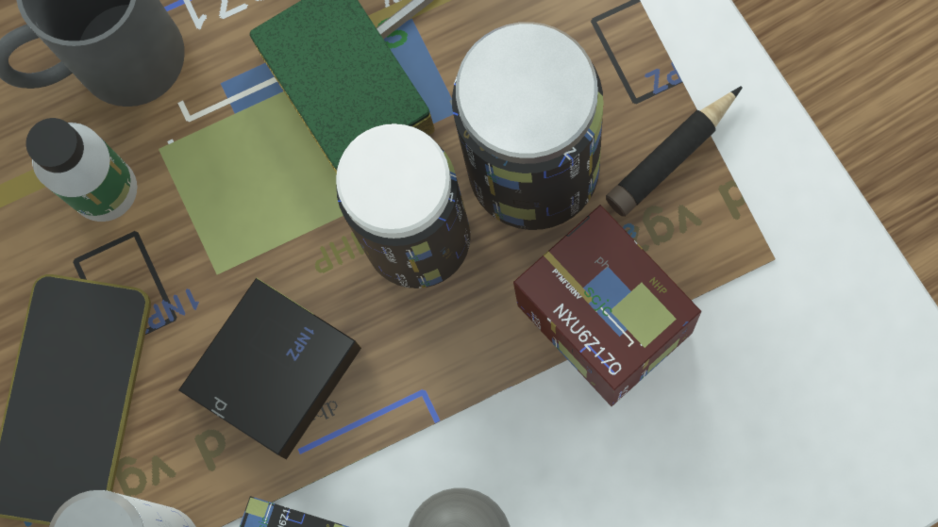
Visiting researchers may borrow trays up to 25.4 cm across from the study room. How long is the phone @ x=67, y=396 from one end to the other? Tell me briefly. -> I'd put the phone @ x=67, y=396 at 15.7 cm.
